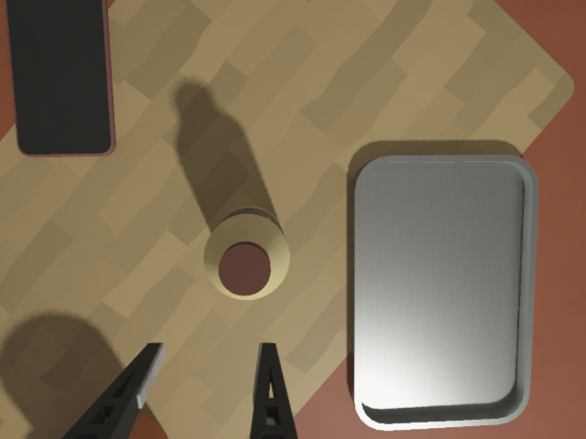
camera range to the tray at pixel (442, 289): 38.7 centimetres
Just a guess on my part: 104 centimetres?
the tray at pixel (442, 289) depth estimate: 38.7 centimetres
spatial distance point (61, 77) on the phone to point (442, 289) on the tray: 35.9 centimetres
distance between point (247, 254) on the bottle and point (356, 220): 13.9 centimetres
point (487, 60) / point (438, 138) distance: 7.7 centimetres
